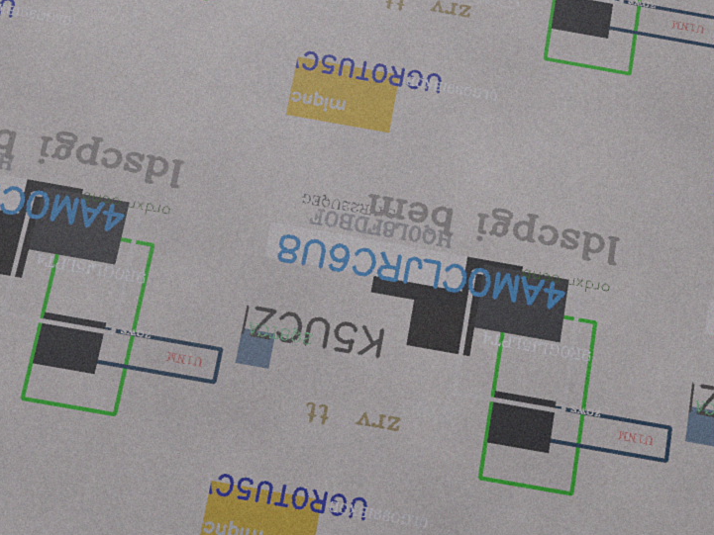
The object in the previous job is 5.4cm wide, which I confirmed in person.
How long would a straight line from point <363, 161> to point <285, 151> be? Straight line: 1.3cm.
